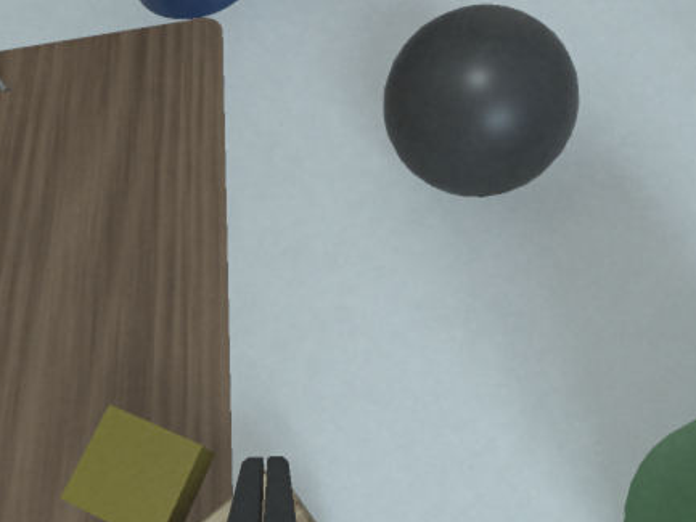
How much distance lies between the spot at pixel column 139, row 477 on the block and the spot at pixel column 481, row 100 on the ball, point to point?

approximately 16 centimeters

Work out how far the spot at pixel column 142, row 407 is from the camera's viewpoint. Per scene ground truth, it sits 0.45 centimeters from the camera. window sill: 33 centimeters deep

About 23.9 centimeters, going by the photo. Is 0.45 centimeters a typo?

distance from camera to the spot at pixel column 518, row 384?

approximately 23.3 centimeters

